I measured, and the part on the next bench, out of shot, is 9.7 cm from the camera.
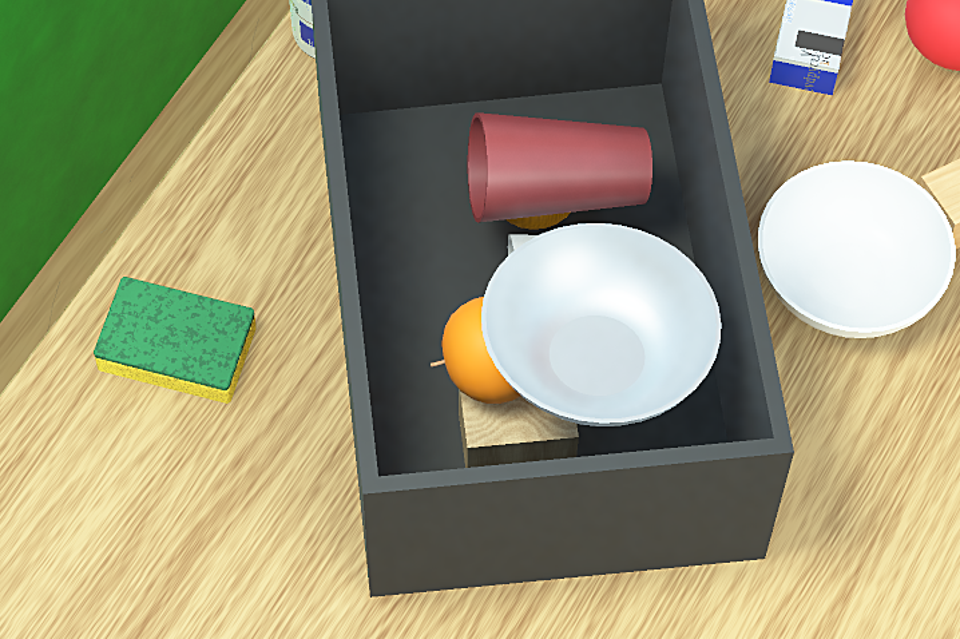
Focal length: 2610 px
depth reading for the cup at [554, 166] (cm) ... 173
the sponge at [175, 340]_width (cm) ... 7
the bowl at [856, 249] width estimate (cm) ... 13
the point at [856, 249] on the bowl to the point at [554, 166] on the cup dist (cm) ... 25
